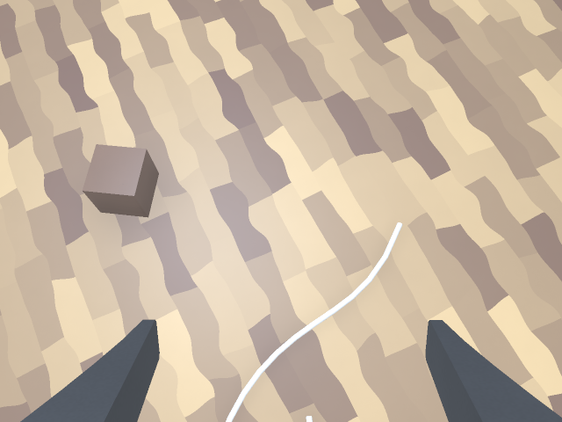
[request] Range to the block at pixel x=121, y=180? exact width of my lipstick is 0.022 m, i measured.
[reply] Depth: 0.421 m.
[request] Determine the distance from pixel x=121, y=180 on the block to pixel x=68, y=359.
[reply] Roughly 0.143 m in a straight line.
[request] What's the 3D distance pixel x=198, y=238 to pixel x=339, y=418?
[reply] Just about 0.178 m.
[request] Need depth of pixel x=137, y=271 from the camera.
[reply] It's roughly 0.435 m from the lens.
